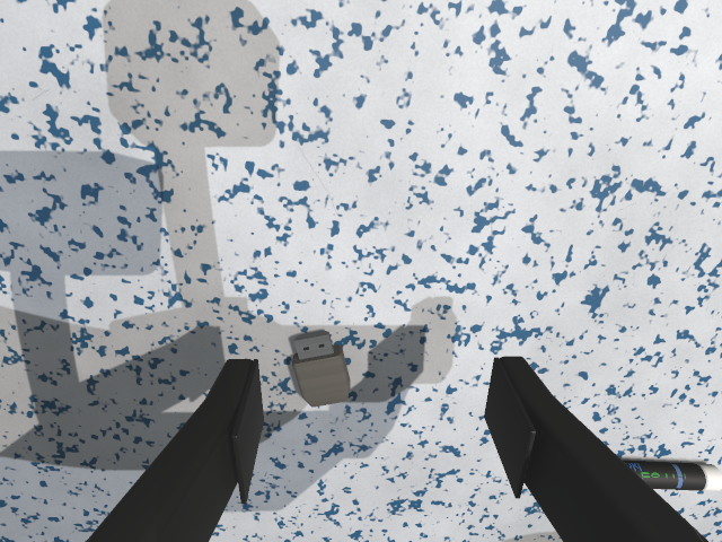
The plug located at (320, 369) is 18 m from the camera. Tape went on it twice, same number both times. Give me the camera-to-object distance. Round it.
About 18 centimeters, going by the photo. Is 18 m a typo?
